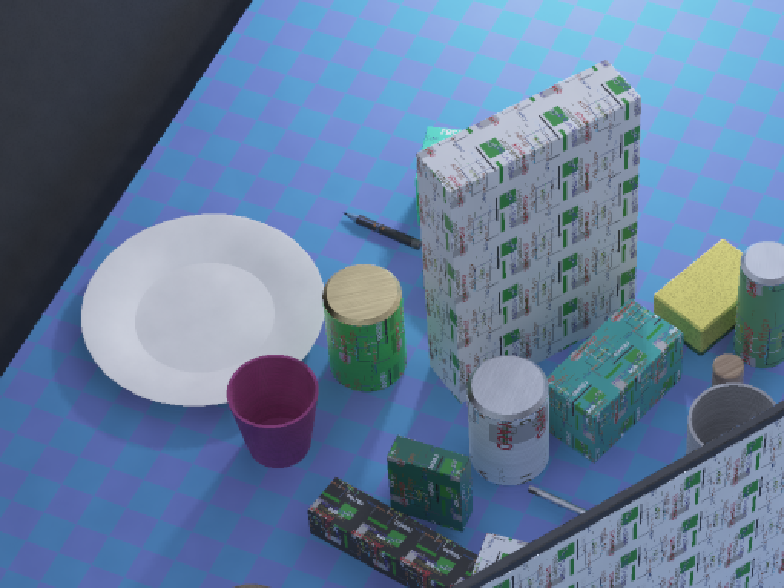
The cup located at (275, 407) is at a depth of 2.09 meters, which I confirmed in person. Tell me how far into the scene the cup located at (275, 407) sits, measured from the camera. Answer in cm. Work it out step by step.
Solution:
Distance from the camera ≈ 209.0 cm (from the question)
So the depth is 209.0 cm.
